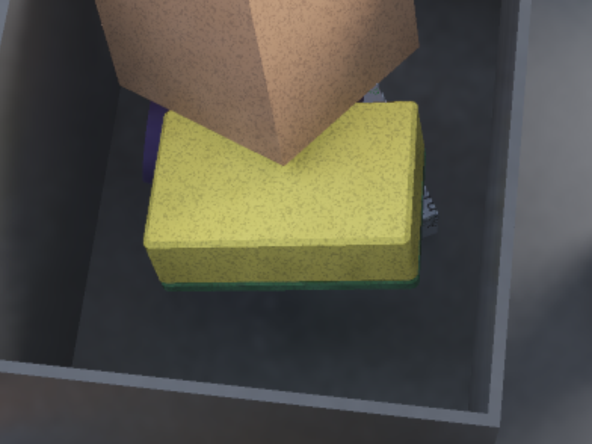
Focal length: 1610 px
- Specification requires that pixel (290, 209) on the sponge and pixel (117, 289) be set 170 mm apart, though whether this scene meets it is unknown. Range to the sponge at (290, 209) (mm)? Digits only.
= 647
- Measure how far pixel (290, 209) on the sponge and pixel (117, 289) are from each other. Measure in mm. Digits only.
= 176
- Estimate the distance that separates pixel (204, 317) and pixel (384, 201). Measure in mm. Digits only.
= 176
